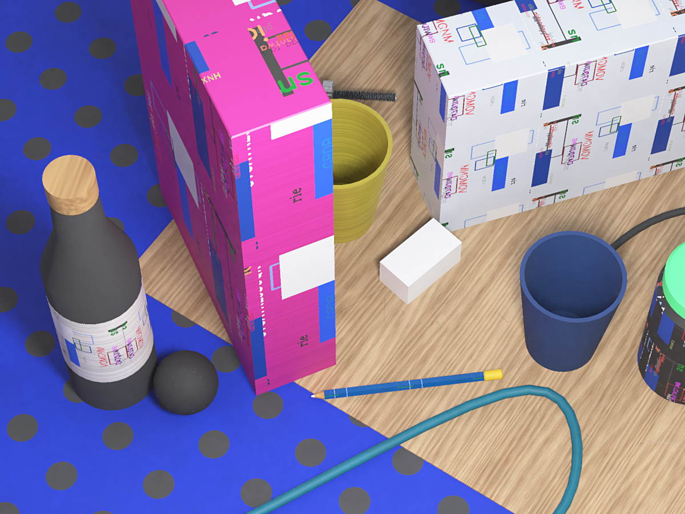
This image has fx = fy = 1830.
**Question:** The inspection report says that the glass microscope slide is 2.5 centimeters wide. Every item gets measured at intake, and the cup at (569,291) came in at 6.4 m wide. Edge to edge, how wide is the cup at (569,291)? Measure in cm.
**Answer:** That 6.4 m doesn't fit this picture. I'd estimate 6.4 centimeters.

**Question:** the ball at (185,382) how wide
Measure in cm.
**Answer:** about 4.2 centimeters

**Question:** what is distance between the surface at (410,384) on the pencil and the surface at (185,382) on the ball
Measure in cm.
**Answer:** about 15.1 centimeters

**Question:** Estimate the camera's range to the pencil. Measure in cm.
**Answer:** about 121.6 centimeters

